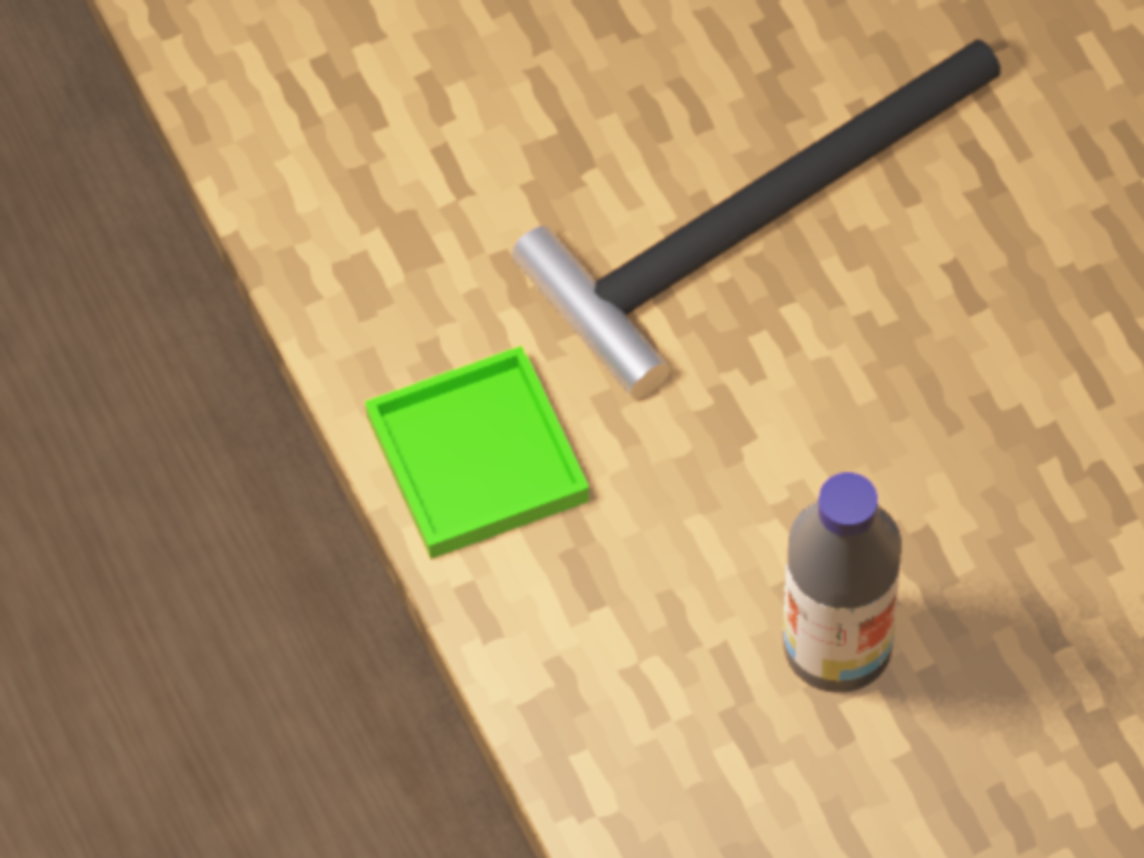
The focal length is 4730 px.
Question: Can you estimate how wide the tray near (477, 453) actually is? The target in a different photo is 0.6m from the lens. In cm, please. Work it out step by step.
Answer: Depth ≈ 255.5 cm
Opposite edges: (394, 481), (556, 422)
Size in pixels = sqrt((556 - 394)^2 + (481 - 422)^2) = 172 px
Real size = depth * size in pixels / focal length = 255.5 * 172 / 4730 = 9.3 cm
